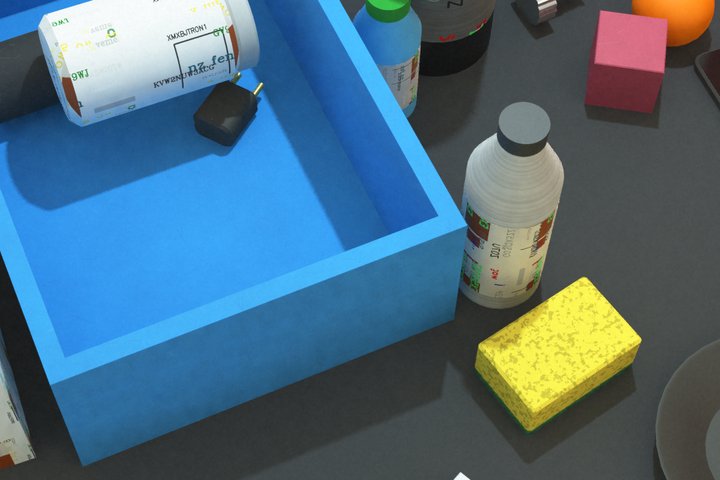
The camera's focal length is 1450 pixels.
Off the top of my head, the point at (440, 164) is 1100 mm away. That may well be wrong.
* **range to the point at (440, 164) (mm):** 1032
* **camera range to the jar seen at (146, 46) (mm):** 949
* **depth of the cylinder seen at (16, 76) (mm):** 1004
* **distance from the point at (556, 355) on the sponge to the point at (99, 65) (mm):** 349
